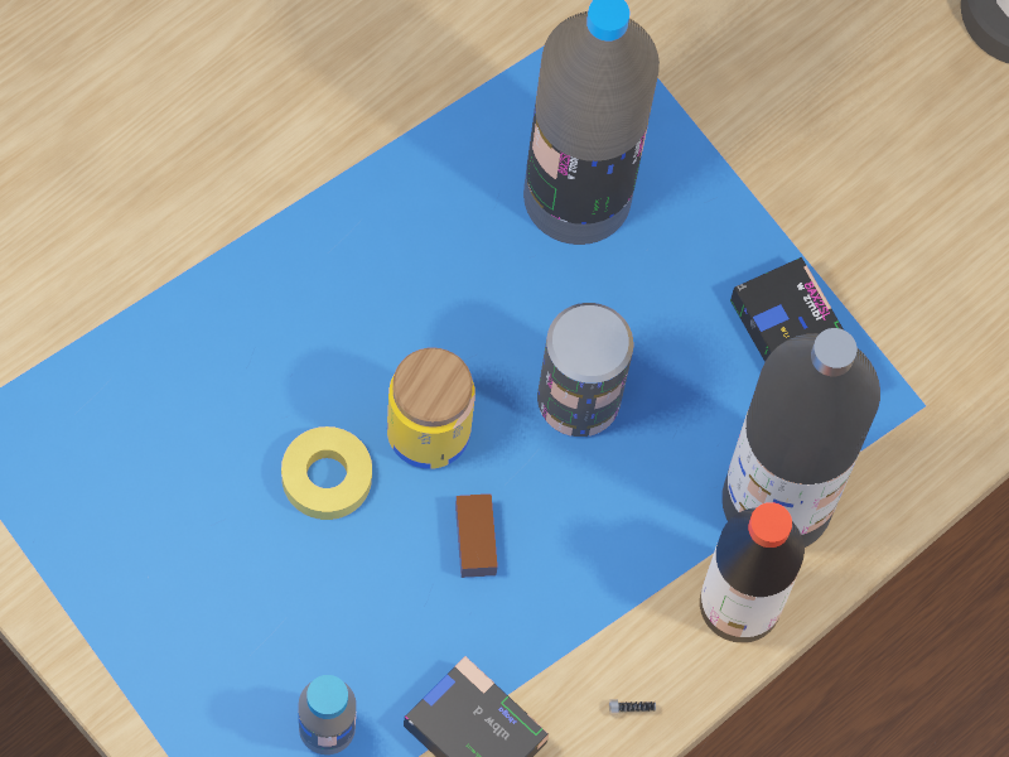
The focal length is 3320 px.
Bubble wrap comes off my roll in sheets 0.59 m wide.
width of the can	0.06 m.
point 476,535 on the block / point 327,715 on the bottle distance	0.21 m.
